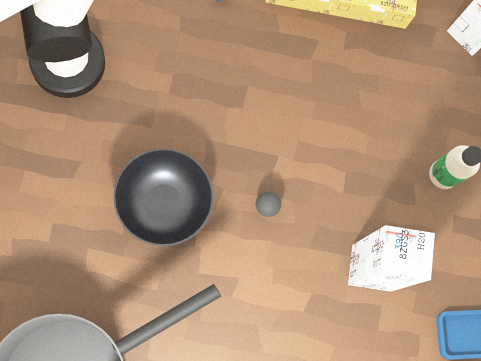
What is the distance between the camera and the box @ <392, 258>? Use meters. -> 1.133 metres
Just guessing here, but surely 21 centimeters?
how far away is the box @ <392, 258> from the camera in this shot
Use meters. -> 1.133 metres
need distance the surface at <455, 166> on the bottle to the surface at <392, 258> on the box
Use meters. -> 0.238 metres
